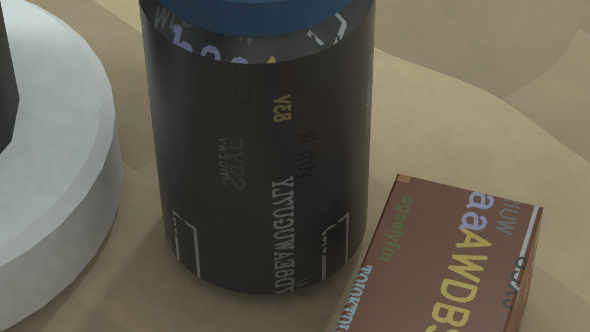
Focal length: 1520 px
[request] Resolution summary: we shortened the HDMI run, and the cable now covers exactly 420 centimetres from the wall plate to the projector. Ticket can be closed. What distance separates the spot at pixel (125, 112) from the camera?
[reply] 52.2 centimetres
